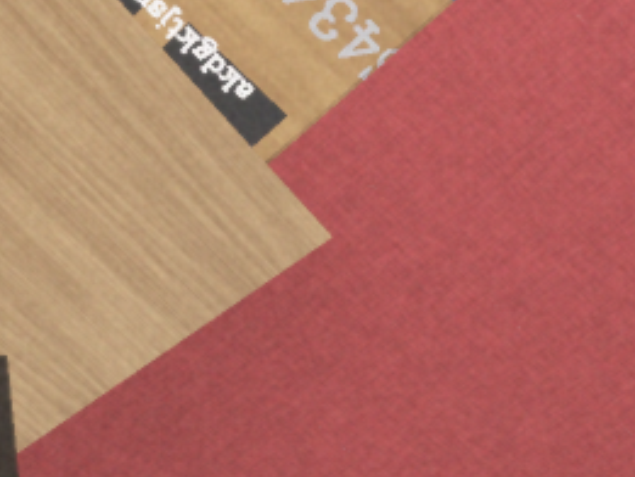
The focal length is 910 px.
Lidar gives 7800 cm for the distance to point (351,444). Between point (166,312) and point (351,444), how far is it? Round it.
105 cm.

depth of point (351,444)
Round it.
7800 cm can't be right. It looks like about 128 cm.

